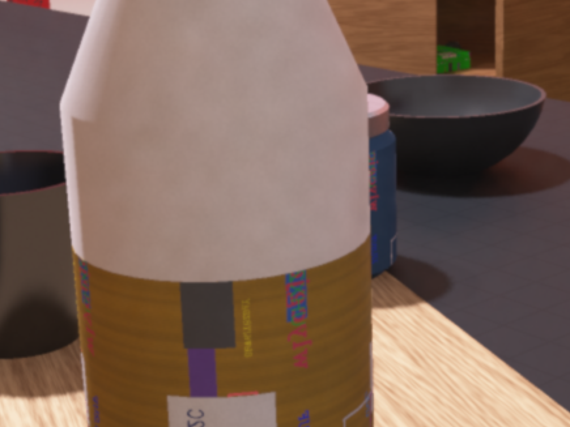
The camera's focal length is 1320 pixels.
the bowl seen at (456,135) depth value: 882 mm
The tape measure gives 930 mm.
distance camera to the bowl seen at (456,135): 930 mm
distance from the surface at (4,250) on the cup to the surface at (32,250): 13 mm
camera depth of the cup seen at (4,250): 653 mm
